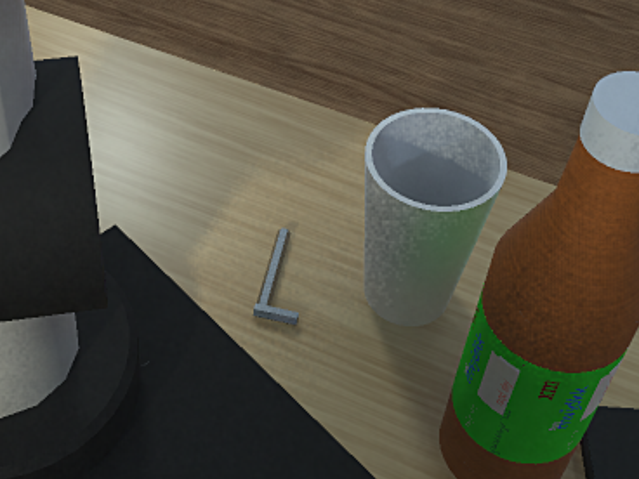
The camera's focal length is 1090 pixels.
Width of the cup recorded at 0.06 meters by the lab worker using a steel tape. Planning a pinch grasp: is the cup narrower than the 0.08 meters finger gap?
Yes.
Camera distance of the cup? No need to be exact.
Approximately 0.52 meters.
